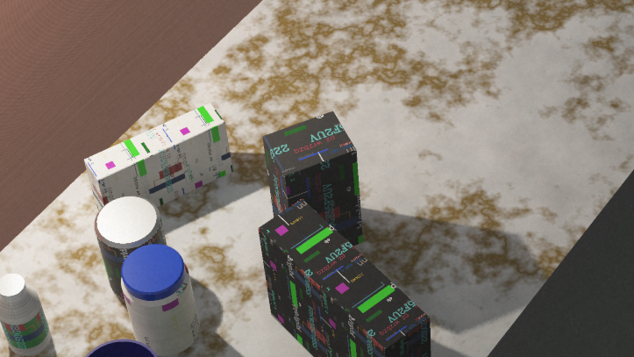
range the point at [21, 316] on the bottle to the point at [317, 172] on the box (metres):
0.36
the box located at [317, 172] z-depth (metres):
1.82
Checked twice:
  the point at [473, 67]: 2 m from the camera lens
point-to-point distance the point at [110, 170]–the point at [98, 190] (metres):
0.03
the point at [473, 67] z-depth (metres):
2
